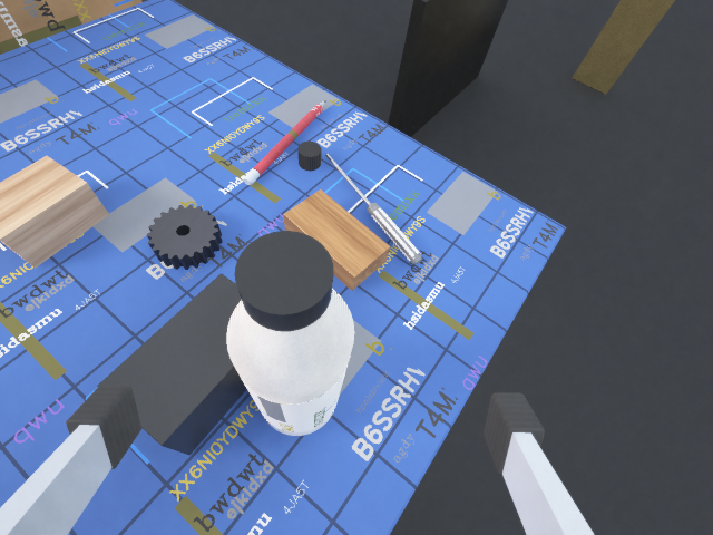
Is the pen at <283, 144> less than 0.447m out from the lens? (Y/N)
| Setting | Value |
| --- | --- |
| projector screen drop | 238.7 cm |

Y

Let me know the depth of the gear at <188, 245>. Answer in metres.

About 0.287m

